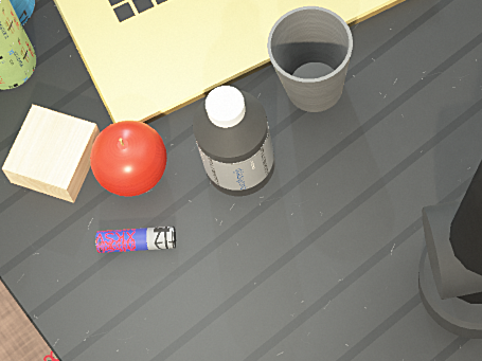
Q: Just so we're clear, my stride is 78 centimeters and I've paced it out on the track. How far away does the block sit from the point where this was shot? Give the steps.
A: Real span ~ 6.6 cm
Endpoints: (15, 141), (90, 165)
Span in the image = sqrt((90 - 15)**2 + (165 - 141)**2) = 79 px
Focal length ~ 1400 px
Depth = focal length * real span / span in the image = 1400 * 6.6 / 79 = 117.0 cm
